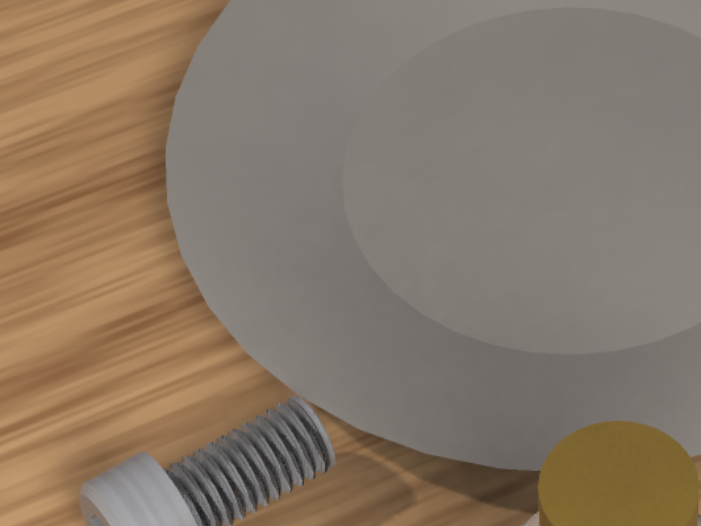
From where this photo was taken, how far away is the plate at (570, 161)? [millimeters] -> Somewhere near 759 millimetres.
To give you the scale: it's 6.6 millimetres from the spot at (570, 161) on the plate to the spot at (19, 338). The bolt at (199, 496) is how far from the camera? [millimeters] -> 679 millimetres, roughly.
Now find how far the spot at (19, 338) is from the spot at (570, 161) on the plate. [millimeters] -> I think there's been a mix-up: it looks like 146 millimetres, not 6.6 millimetres.
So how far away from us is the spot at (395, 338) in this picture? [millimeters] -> About 721 millimetres from the camera.
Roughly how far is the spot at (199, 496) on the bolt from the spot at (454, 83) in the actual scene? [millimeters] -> About 154 millimetres apart.
